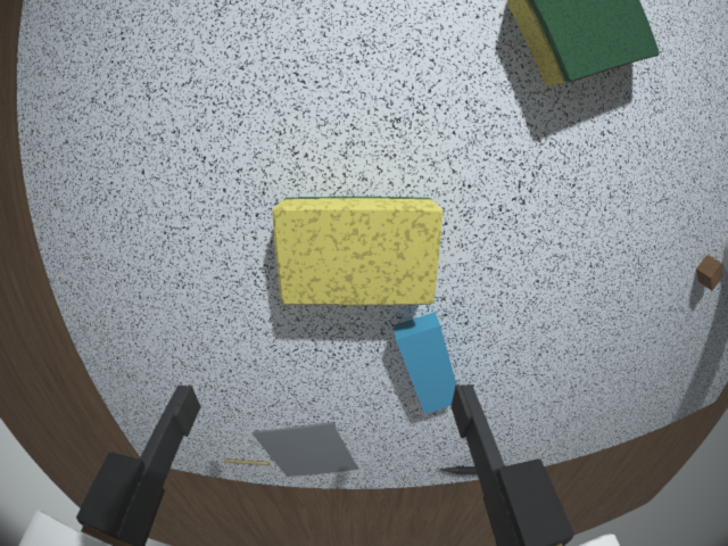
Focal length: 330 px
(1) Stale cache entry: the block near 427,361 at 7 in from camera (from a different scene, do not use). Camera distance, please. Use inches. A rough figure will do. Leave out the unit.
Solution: 10
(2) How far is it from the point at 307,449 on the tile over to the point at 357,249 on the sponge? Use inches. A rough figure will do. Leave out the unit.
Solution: 9
